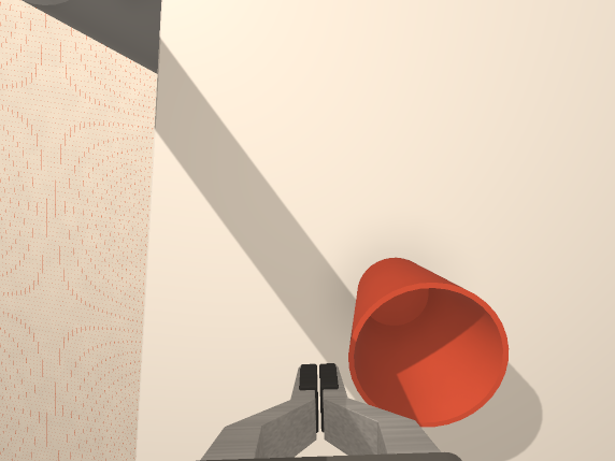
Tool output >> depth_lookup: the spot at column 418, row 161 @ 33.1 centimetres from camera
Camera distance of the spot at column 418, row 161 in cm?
33.1 centimetres.

